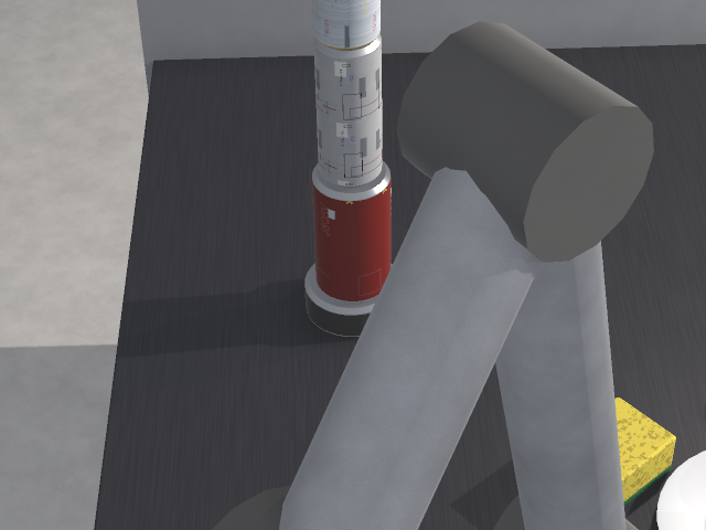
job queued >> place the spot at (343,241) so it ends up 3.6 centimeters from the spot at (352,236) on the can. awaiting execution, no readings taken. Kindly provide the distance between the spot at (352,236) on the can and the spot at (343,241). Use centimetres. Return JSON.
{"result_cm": 0.9}

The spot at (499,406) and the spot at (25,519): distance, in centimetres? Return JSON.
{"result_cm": 106.3}

